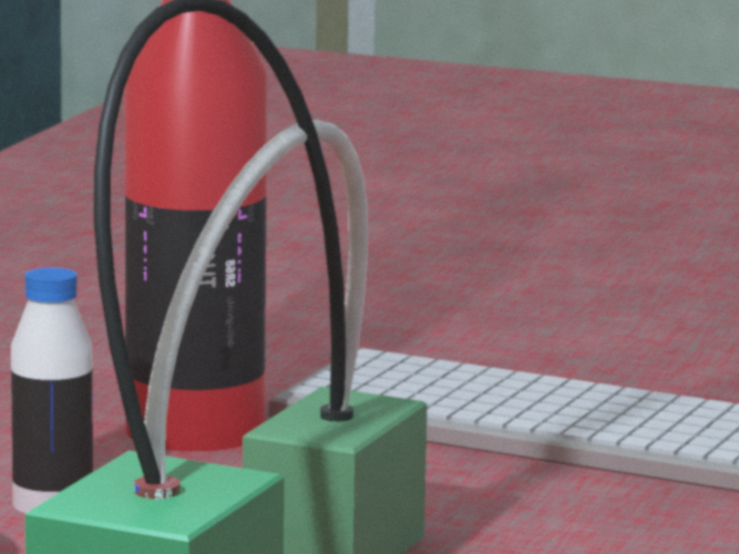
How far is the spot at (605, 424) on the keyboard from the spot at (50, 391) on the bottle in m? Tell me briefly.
Close to 0.37 meters.
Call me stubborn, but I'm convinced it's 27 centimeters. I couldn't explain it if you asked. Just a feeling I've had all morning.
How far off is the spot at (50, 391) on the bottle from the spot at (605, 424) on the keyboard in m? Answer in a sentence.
The distance is about 0.37 meters.
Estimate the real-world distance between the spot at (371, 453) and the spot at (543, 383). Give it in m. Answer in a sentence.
That's roughly 0.36 meters.
